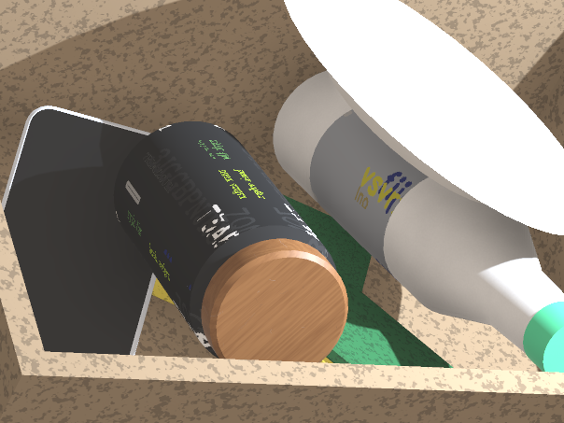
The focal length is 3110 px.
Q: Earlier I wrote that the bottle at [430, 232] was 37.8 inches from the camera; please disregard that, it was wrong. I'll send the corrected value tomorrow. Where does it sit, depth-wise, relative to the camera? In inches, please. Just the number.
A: 52.6
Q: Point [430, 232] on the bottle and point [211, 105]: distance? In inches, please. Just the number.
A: 6.6
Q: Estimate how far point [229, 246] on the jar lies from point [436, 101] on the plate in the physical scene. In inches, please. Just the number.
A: 8.3
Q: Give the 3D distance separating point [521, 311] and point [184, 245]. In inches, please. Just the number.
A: 6.3
